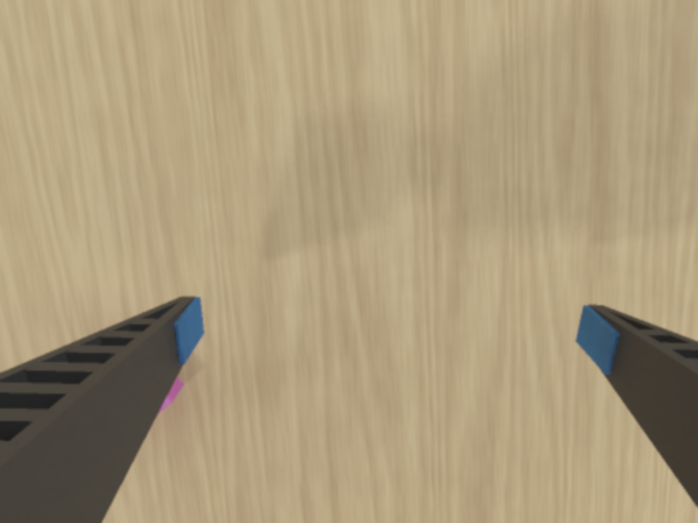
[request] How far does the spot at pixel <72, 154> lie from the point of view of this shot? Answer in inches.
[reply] Depth: 5.5 inches.
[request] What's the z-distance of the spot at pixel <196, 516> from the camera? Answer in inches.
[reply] 6.4 inches.
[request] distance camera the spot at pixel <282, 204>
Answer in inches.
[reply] Its depth is about 5.8 inches.
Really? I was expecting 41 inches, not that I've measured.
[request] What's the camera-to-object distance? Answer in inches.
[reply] The camera is 5.8 inches from the spot at pixel <282, 204>.
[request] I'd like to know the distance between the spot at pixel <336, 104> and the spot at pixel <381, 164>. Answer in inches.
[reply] Roughly 0.9 inches.
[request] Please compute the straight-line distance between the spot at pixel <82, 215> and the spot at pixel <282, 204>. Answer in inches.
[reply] 2.5 inches
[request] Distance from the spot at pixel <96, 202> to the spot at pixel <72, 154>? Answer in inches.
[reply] Roughly 0.6 inches.
